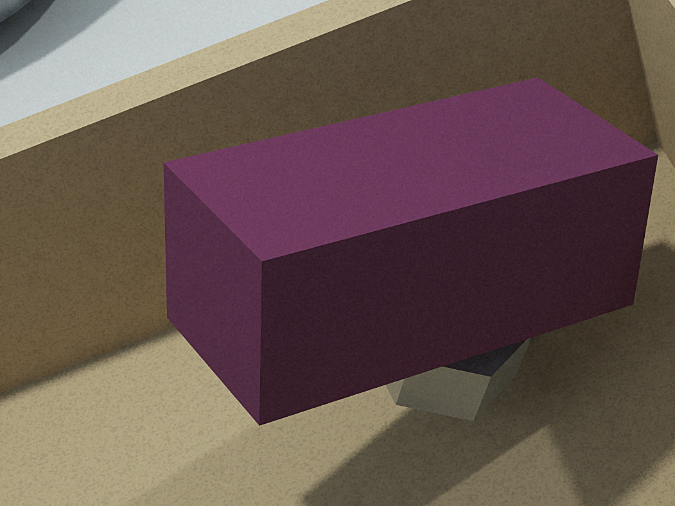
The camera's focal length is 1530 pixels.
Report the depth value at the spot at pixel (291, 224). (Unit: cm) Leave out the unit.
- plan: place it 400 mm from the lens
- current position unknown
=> 29.9
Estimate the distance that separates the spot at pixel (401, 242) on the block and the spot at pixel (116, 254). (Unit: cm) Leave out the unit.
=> 12.6
